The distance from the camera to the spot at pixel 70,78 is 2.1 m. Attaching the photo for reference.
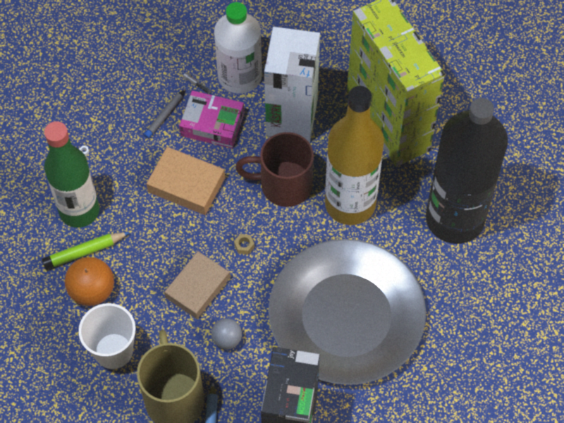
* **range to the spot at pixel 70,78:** 2.1 m.
